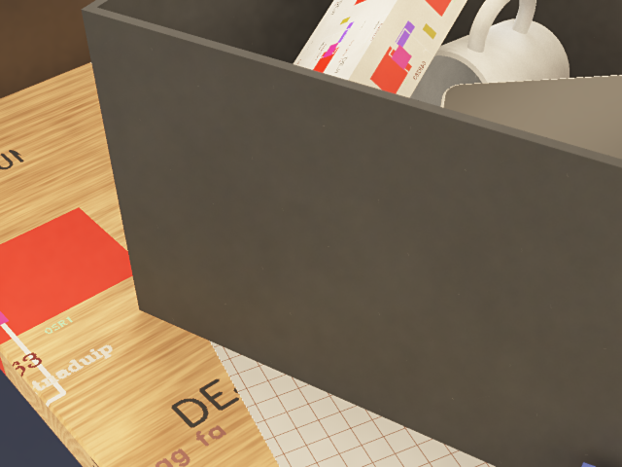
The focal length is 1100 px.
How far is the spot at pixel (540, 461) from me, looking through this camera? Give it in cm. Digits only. 59.3
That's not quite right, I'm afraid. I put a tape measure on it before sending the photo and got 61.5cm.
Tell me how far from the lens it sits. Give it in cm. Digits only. 61.5
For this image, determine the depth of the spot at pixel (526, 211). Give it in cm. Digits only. 52
